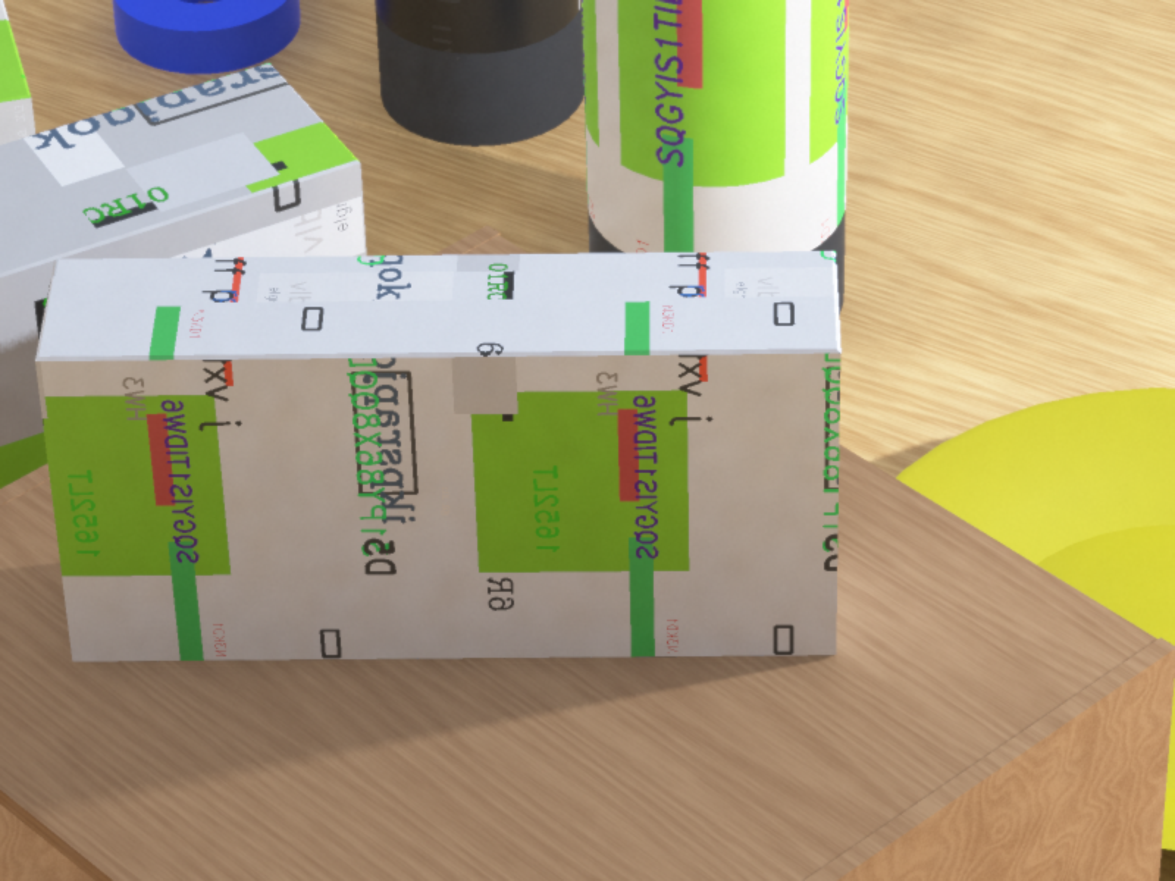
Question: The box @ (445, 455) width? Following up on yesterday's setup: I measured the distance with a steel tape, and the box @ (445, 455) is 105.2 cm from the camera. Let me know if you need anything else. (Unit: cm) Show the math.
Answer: Distance from the camera = 105.2 cm (given)
Edge pixels: (436, 255), (440, 658)
Size in pixels = sqrt((440 - 436)**2 + (658 - 255)**2) = 403 px
Focal length ~ 4410 px
True size = distance from the camera * size in pixels / focal length = 105.2 * 403 / 4410 = 9.6 cm
